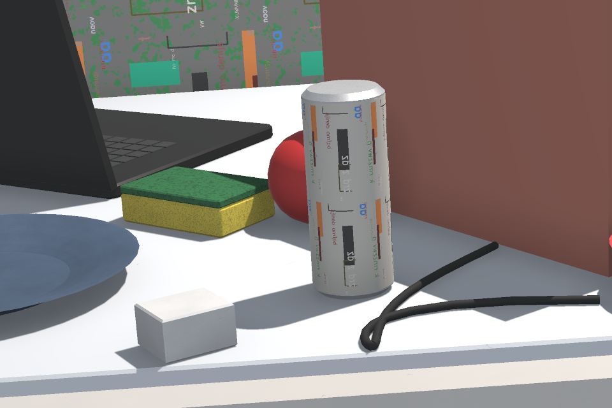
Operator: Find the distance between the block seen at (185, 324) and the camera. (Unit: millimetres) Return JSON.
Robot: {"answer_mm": 865}
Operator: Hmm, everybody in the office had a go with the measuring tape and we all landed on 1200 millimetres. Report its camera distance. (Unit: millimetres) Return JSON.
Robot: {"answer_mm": 1200}
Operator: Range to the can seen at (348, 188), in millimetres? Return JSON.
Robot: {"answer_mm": 1288}
